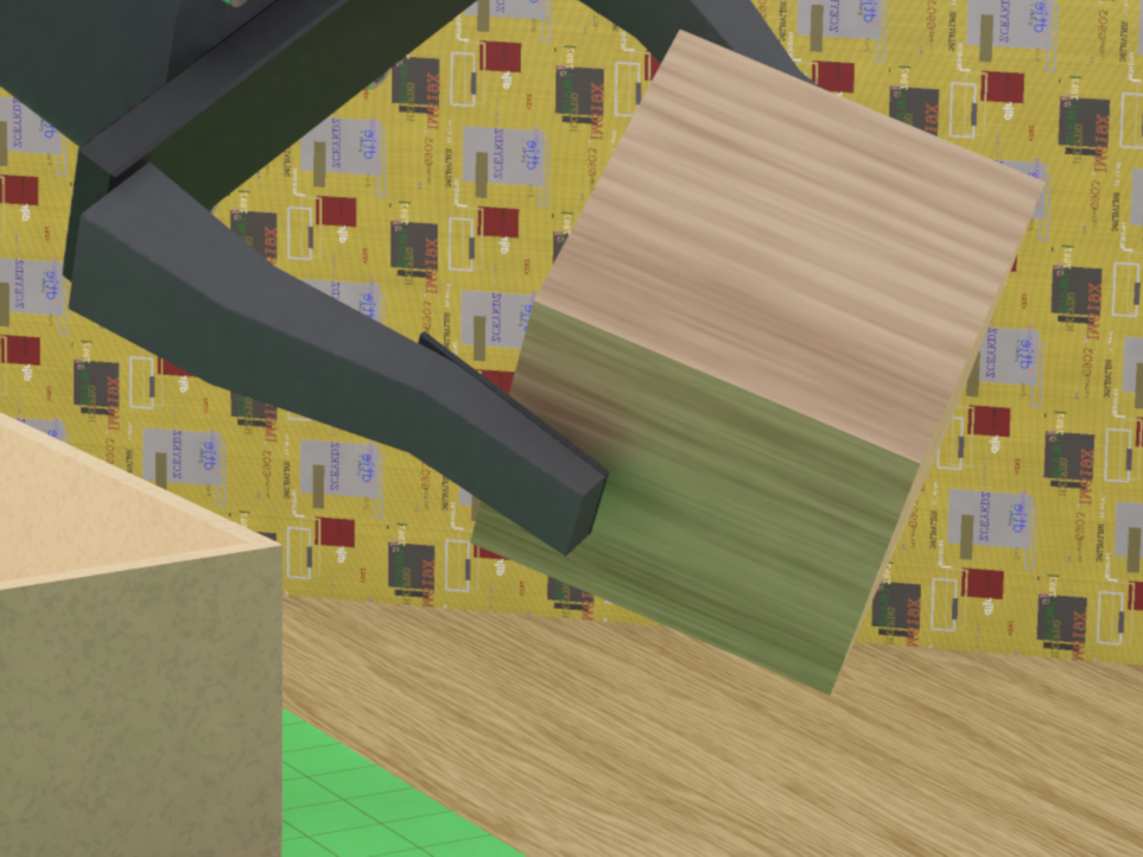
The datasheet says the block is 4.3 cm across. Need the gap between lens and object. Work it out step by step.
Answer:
True span = 4.3 cm (given)
Opposite edges: (549, 273), (941, 440)
Apparent span = √((941 - 549)² + (440 - 273)²) = 426 px
Focal length ≈ 4490 px
Distance = focal length × true span / apparent span = 4490 × 4.3 / 426 = 45.3 cm
